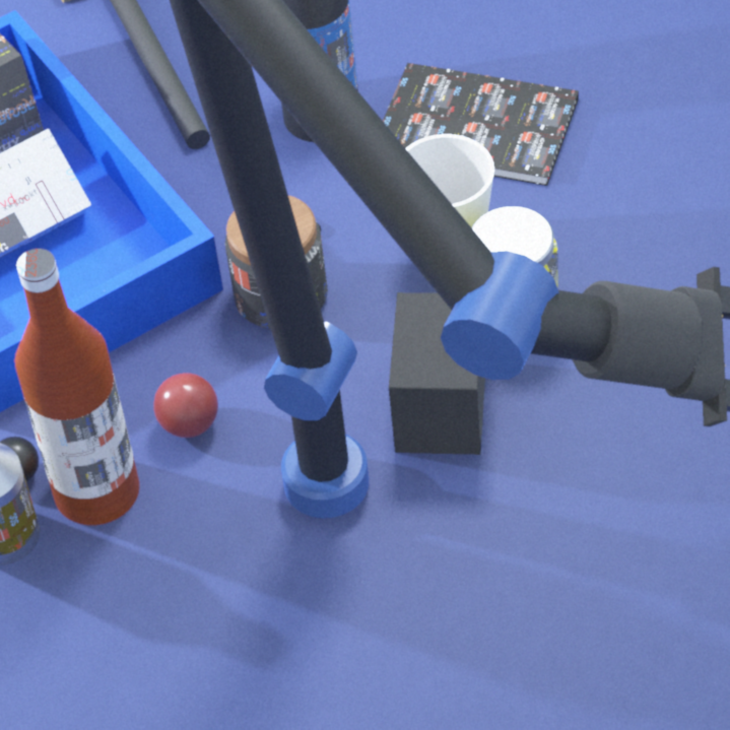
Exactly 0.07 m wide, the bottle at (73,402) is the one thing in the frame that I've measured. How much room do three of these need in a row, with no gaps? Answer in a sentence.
That comes to 0.21 m.
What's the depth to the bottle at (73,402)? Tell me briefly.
Depth: 1.79 m.
